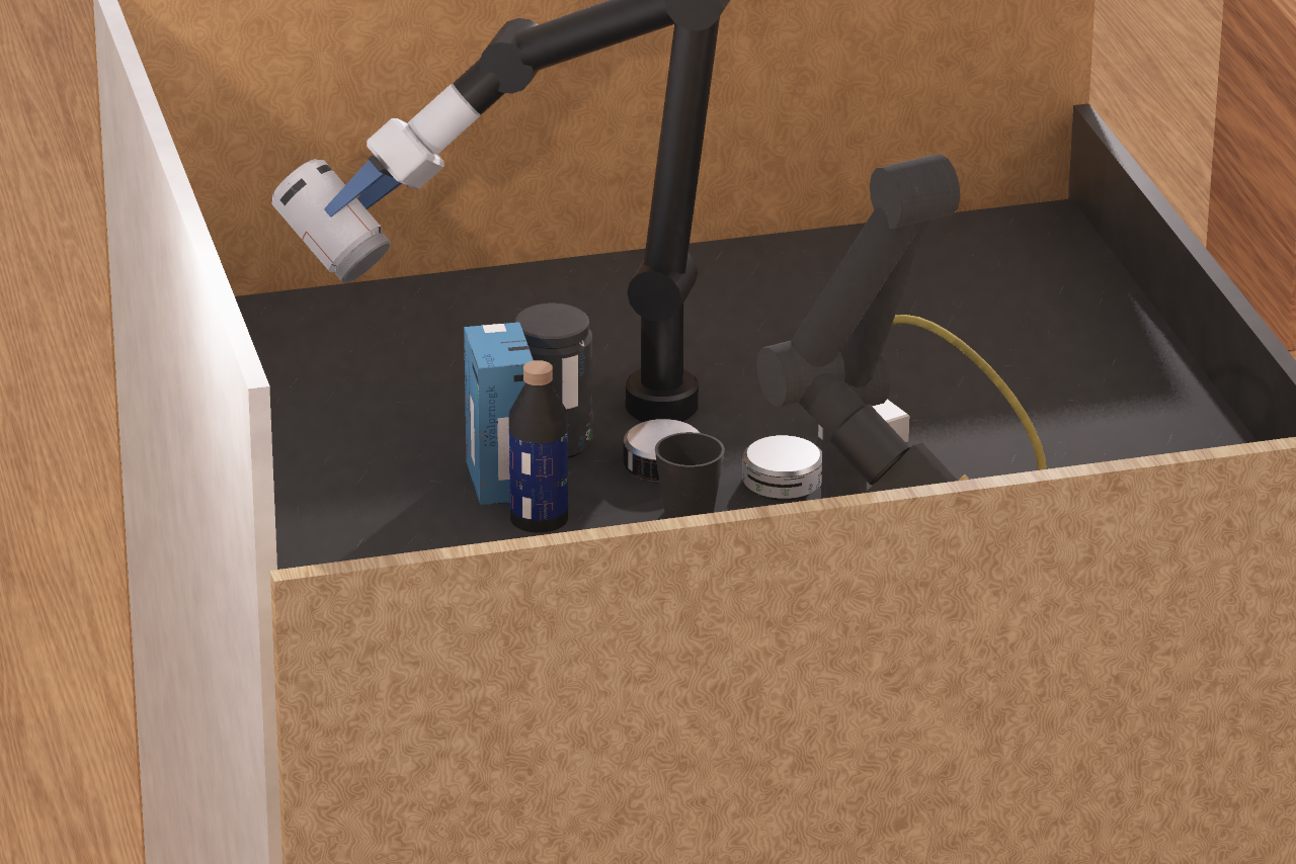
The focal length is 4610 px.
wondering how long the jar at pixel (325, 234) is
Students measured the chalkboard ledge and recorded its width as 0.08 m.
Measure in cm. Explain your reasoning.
Depth ≈ 498.4 cm
Endpoints: (290, 173), (371, 267)
Size in the image = √((371 - 290)² + (267 - 173)²) = 124 px
True size = depth · size in the image / focal length = 498.4 · 124 / 4610 = 13.4 cm
